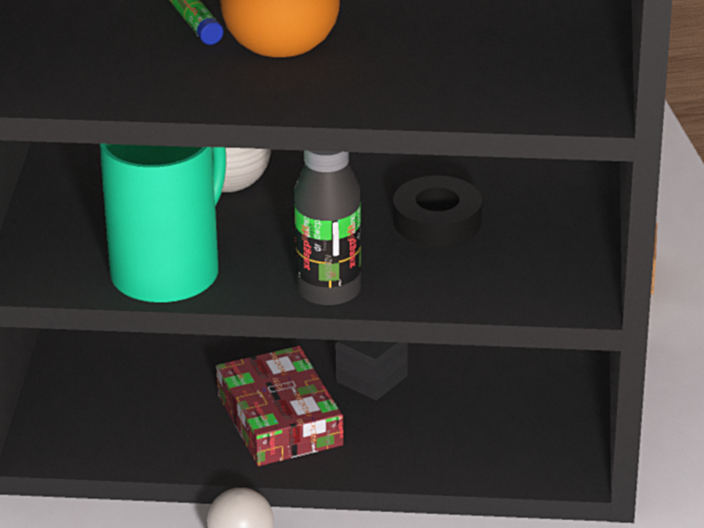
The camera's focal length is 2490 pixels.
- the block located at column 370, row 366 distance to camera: 6.2 feet
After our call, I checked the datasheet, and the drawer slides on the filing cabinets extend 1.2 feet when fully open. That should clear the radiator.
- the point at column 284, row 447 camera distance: 6 feet
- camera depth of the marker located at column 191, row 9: 5.7 feet
